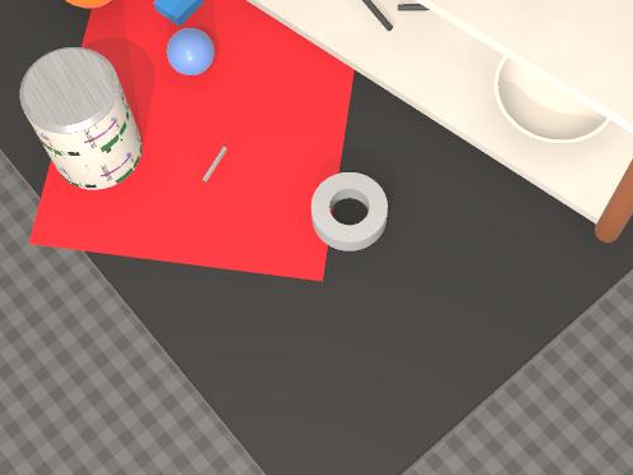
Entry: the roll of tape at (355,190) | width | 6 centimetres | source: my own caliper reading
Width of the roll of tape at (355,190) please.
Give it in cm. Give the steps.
True span: about 6.0 cm (as stated)
So the width is 6.0 cm.
